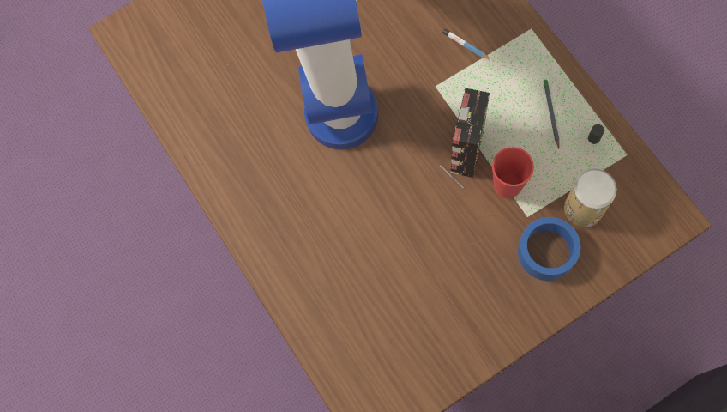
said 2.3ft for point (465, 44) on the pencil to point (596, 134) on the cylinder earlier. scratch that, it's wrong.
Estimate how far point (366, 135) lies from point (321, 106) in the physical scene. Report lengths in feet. 0.5ft
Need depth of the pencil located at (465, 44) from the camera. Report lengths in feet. 5.4ft
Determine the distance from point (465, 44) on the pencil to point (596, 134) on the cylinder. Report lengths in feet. 0.9ft
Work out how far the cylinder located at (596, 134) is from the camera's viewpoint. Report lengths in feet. 5.1ft
